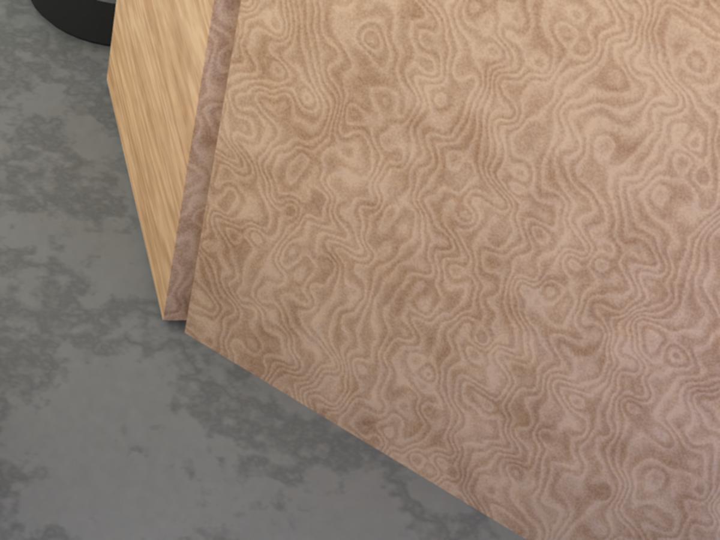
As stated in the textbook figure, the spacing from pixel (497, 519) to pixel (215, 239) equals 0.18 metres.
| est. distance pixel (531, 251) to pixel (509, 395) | 0.07 metres |
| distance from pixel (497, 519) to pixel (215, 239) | 0.18 metres |
